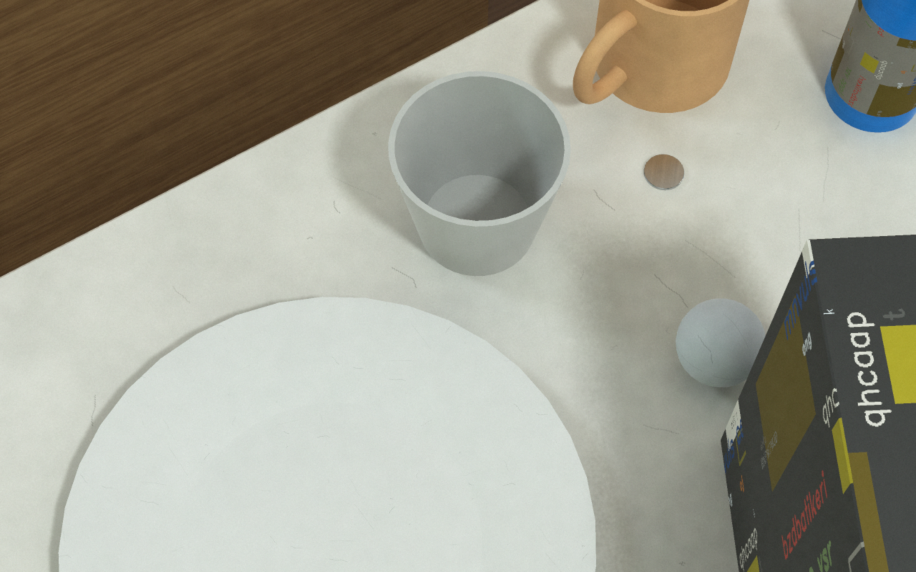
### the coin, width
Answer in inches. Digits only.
0.8

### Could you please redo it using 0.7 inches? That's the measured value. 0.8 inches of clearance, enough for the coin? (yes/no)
yes

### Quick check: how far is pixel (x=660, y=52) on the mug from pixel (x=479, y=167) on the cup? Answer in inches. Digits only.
3.6

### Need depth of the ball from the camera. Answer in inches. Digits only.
24

